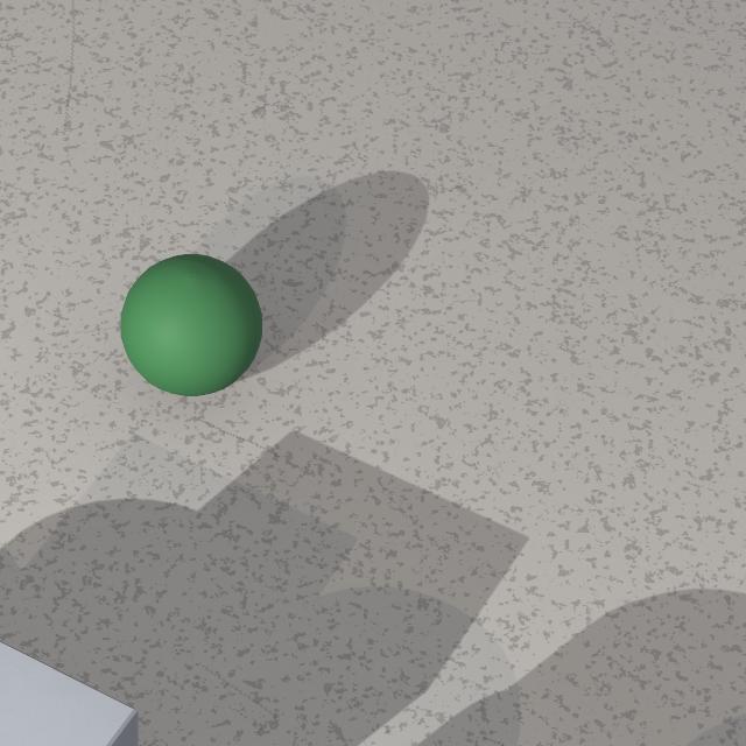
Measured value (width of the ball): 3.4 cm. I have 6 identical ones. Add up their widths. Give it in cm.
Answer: 20.4
